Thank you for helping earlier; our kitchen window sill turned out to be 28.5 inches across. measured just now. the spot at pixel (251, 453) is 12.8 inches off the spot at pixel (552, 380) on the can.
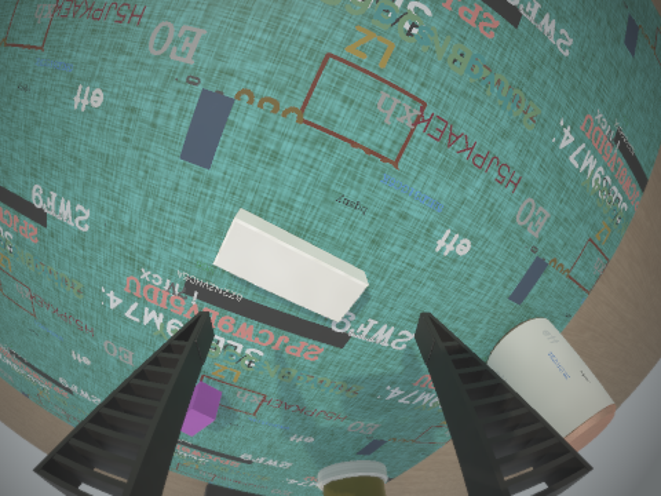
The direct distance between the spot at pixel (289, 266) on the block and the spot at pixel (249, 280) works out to 1 inch.
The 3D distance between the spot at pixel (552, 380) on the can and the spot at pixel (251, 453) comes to 12.8 inches.
